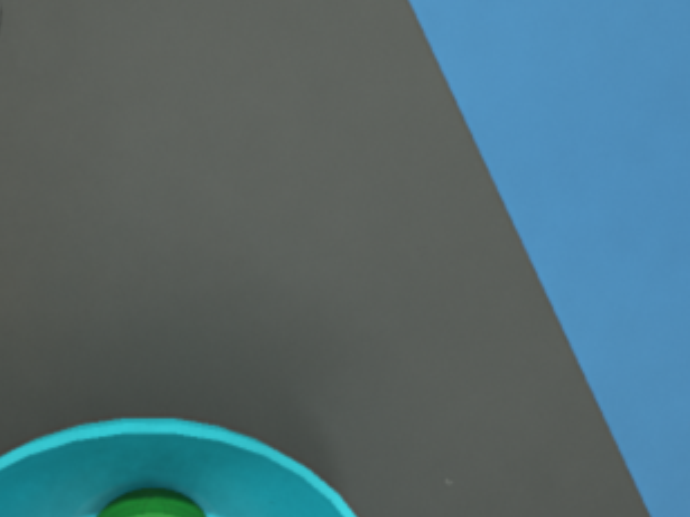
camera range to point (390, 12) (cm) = 21.1
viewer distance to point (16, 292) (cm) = 18.5
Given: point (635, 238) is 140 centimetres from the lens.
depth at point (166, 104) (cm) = 18.8
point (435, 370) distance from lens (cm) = 23.5
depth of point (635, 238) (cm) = 140
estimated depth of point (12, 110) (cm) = 17.4
